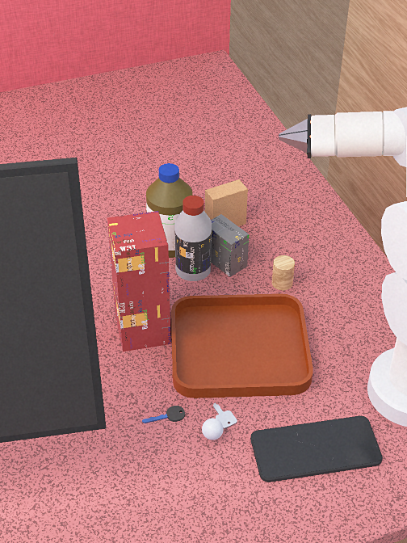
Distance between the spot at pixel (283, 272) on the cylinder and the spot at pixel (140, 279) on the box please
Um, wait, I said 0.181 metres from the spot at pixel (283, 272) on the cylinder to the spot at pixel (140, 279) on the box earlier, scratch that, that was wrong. Just about 0.251 metres.
